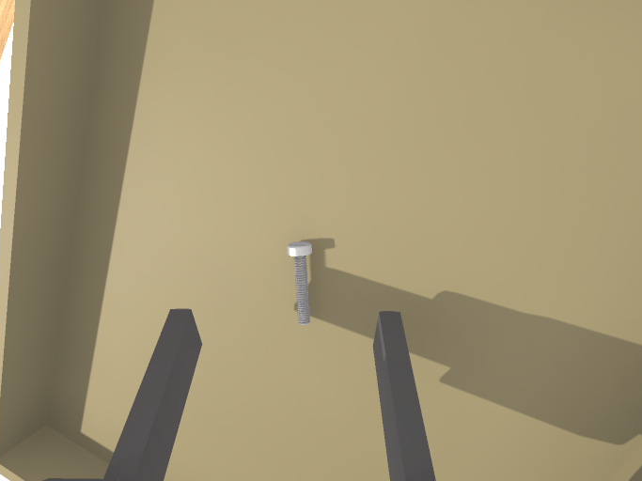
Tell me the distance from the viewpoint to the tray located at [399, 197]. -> 132 millimeters
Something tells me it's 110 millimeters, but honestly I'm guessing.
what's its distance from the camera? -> 132 millimeters
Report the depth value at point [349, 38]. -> 125 millimeters
